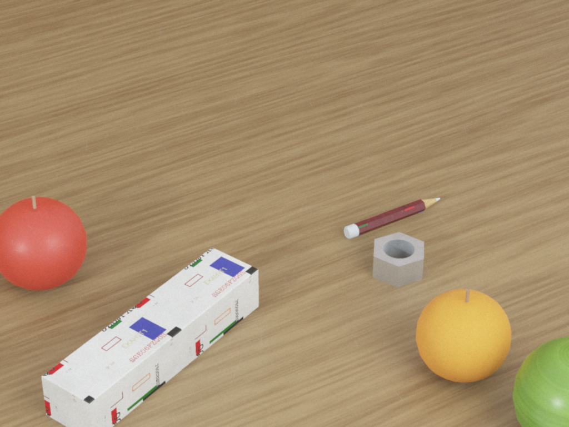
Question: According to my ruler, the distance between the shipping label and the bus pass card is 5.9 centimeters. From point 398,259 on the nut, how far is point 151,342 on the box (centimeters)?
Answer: roughly 21.5 centimeters

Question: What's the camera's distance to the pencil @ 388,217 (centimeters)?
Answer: roughly 116.8 centimeters

